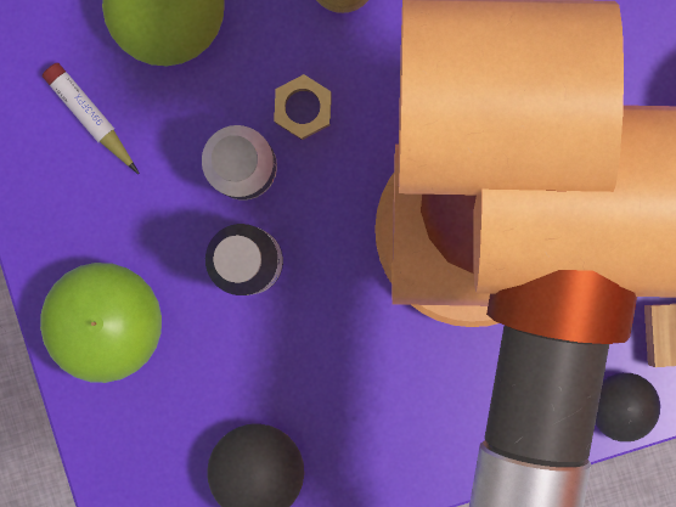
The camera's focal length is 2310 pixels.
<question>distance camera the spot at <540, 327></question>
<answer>roughly 122 cm</answer>
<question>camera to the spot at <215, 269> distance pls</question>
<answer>roughly 150 cm</answer>
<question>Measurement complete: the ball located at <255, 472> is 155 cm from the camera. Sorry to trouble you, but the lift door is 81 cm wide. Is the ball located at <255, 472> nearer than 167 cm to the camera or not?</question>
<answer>yep</answer>
